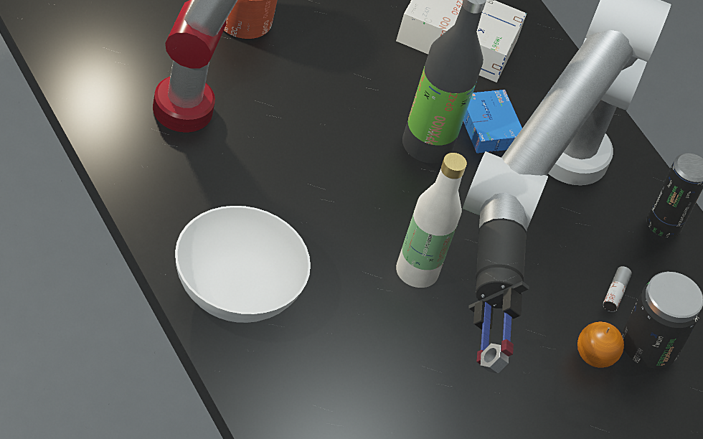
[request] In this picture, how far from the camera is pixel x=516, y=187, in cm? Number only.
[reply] 254
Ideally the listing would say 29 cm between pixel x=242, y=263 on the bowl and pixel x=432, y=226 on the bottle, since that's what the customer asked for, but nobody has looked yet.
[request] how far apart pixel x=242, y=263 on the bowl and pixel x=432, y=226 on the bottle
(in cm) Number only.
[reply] 27
